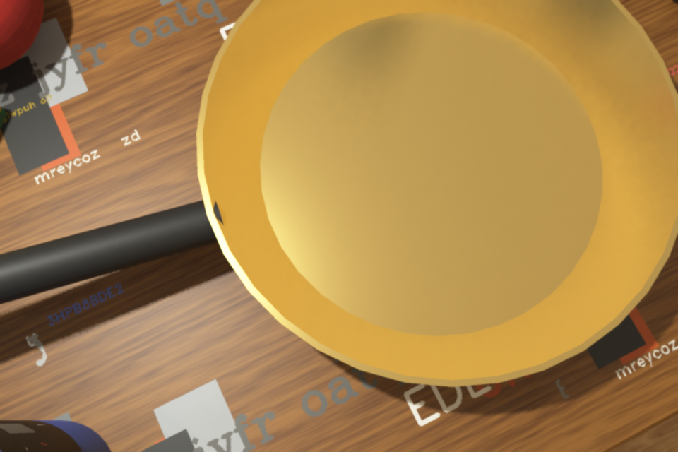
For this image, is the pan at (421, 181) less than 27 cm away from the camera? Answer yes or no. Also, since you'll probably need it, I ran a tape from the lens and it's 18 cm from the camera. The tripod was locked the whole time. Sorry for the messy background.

yes

